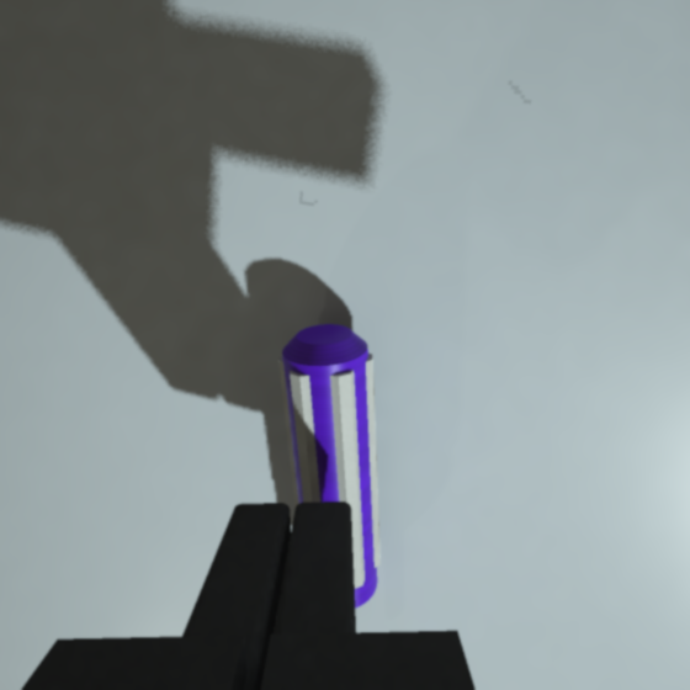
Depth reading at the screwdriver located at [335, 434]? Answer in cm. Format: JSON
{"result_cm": 10}
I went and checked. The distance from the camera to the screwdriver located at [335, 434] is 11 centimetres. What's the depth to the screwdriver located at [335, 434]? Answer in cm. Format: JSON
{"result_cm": 11}
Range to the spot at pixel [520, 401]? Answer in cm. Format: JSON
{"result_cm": 11.7}
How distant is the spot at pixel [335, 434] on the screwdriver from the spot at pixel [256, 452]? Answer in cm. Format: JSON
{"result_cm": 4}
